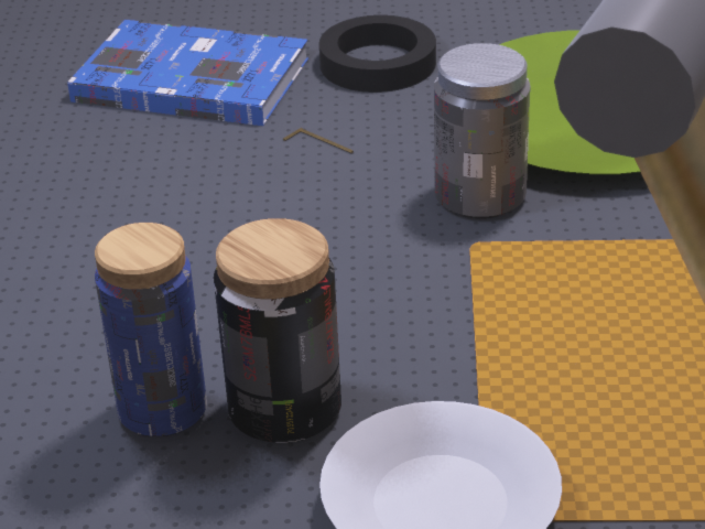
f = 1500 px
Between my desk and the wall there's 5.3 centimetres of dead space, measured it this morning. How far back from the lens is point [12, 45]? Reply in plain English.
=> That's 149.4 centimetres.
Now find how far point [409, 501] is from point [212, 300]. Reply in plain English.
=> Just about 26.7 centimetres.
